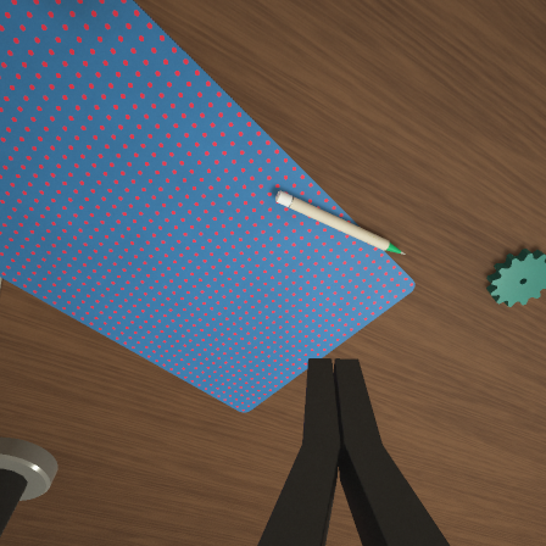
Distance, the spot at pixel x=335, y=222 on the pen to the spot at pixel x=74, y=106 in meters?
~0.179 metres

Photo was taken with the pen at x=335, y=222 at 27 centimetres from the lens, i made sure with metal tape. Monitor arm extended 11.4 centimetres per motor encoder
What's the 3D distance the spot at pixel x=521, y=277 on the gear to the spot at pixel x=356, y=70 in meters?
0.206 metres

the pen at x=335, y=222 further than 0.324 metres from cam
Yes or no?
No.

